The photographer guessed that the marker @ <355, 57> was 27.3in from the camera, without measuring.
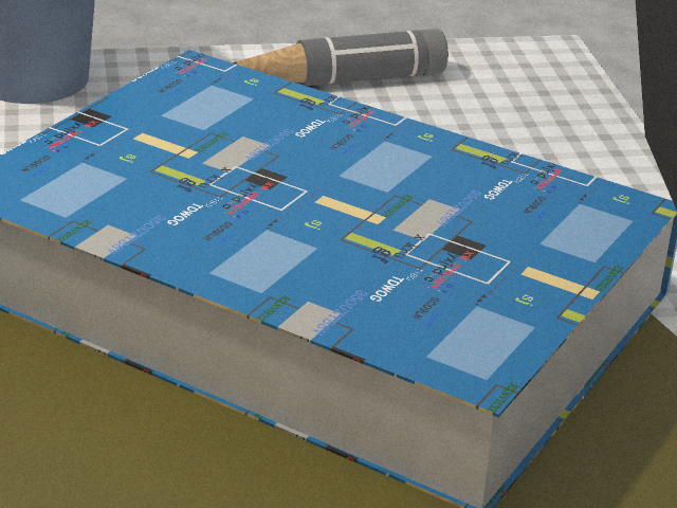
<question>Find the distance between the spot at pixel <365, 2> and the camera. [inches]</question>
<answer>115.8in</answer>
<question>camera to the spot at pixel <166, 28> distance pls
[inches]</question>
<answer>110.1in</answer>
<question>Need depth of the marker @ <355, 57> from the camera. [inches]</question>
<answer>24.7in</answer>
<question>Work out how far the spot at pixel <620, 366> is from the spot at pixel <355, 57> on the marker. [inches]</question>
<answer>8.2in</answer>
